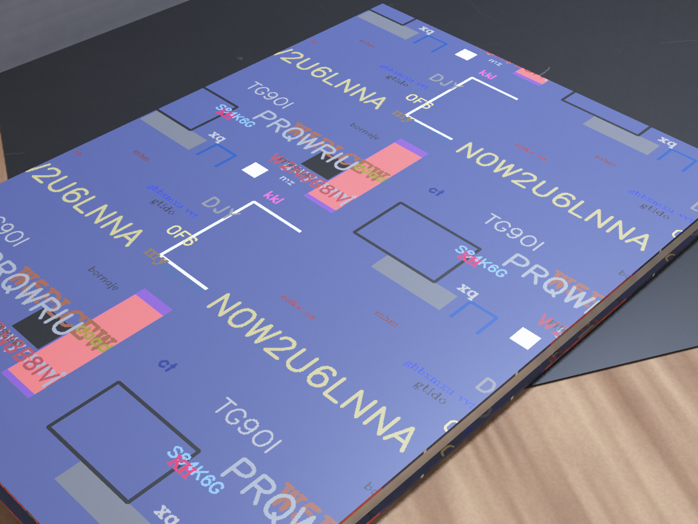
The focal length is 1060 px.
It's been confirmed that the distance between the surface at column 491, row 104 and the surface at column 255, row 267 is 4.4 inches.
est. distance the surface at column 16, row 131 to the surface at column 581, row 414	8.1 inches
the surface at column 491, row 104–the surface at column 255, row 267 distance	4.4 inches
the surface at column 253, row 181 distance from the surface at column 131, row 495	4.6 inches
